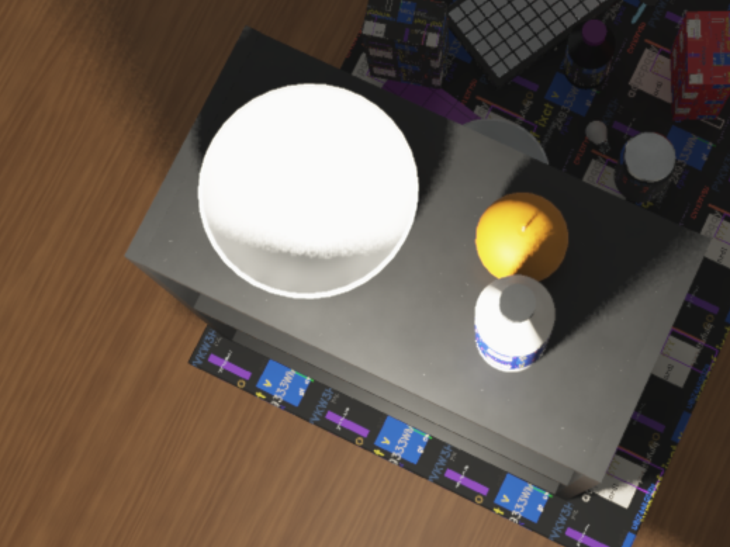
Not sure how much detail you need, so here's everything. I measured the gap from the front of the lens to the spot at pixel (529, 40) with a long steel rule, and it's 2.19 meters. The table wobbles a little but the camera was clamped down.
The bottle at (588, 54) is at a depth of 2.06 meters.
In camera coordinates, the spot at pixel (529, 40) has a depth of 2.19 meters.
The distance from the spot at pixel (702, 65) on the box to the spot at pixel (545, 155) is 0.25 meters.
